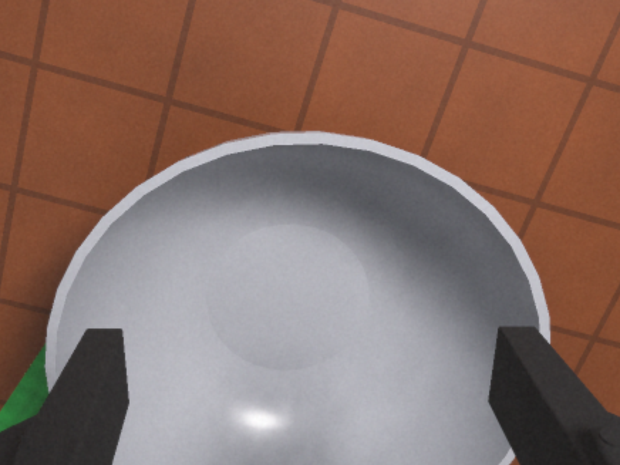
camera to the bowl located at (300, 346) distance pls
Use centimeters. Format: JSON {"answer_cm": 27.6}
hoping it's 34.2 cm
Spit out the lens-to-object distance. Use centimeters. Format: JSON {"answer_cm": 27.6}
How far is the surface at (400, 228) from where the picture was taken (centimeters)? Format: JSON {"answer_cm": 25.2}
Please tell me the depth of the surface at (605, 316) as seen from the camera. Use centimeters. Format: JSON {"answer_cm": 28.8}
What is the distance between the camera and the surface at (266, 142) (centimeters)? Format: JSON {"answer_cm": 19.1}
